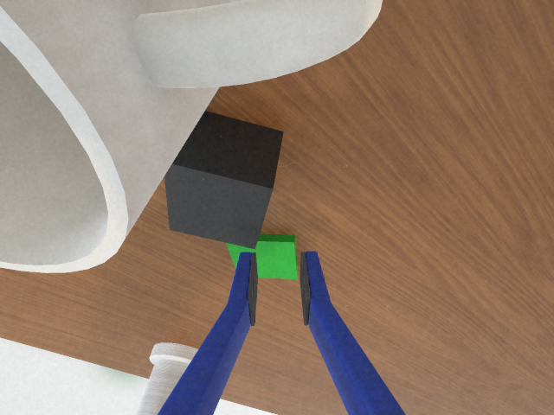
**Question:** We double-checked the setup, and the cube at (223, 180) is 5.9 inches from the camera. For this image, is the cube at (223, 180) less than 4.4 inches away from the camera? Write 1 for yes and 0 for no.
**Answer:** 0

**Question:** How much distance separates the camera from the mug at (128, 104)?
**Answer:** The depth is 2 inches.

